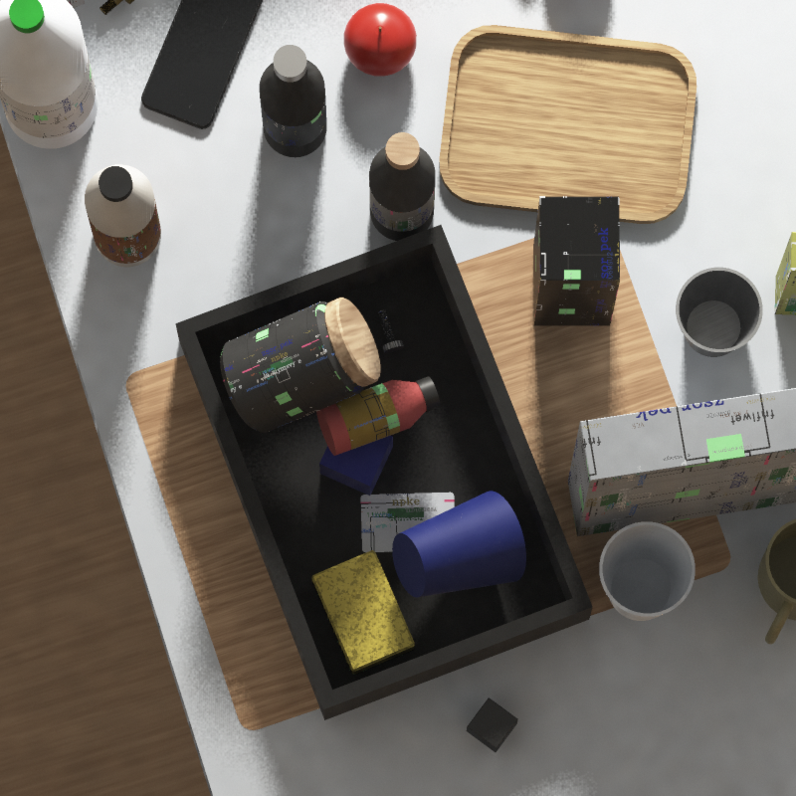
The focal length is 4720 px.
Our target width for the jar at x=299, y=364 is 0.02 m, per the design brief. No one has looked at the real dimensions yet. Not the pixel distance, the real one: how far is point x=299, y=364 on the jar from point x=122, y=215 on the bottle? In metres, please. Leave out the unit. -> 0.21
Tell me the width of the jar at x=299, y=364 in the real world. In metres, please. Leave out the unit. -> 0.09
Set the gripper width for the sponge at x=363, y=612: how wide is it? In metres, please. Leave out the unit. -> 0.06
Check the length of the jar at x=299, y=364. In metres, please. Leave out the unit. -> 0.14
